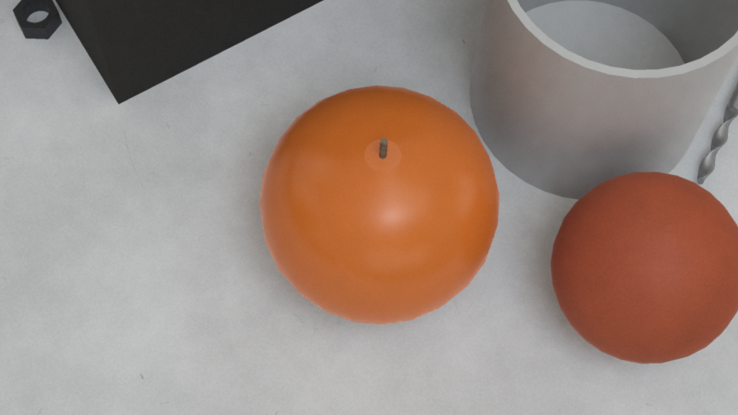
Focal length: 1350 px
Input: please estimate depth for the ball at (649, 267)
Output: Around 439 millimetres.
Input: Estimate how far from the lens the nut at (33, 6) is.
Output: Around 544 millimetres.
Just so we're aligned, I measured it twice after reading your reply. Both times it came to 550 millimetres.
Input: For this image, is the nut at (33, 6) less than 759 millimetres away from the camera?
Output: Yep.
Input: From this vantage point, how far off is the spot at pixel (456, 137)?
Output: Around 455 millimetres.
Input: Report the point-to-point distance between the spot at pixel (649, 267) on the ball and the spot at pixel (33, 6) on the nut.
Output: Around 272 millimetres.
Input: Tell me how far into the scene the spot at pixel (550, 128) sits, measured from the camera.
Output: Around 483 millimetres.
